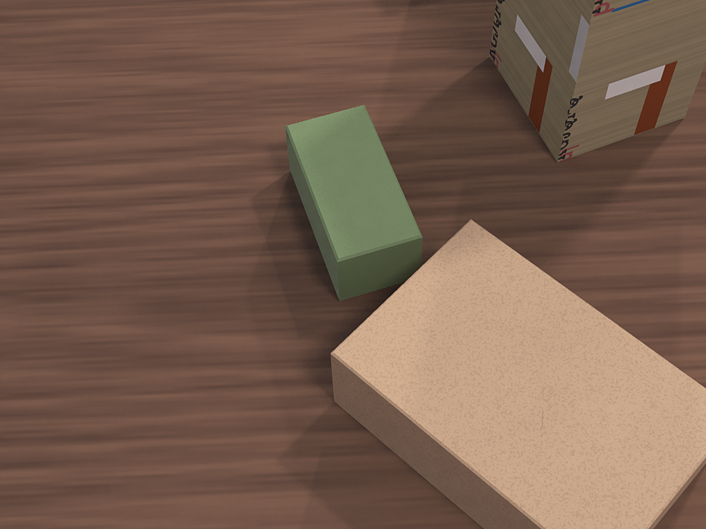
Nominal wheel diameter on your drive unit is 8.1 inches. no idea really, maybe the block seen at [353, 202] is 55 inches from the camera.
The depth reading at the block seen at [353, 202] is 17.5 inches.
